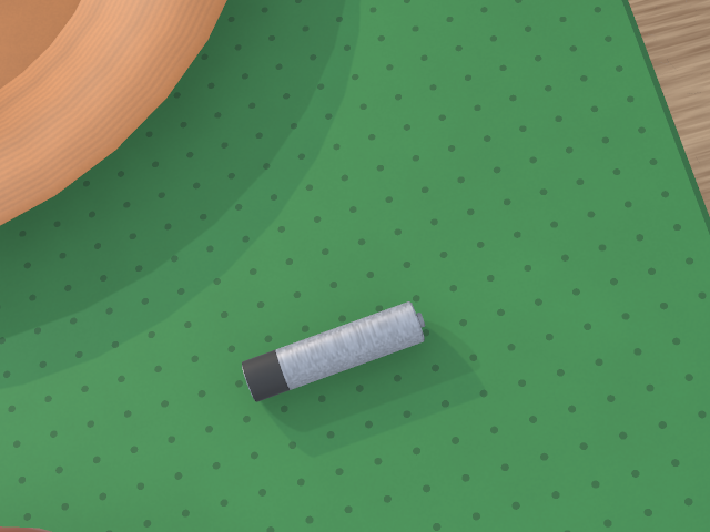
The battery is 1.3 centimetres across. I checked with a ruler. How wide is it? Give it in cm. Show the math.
Physical size ≈ 1.3 cm (your figure)
So the width is 1.3 cm.
